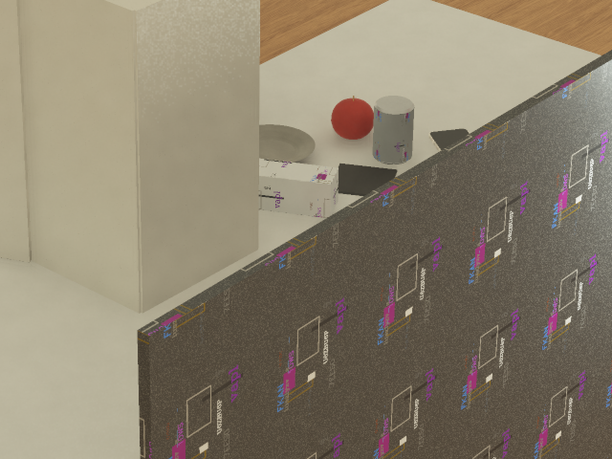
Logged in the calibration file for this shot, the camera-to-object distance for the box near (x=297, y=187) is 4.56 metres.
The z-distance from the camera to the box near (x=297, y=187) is 4.56 metres.
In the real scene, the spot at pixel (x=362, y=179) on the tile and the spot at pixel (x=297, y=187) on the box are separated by 0.21 metres, point to point.
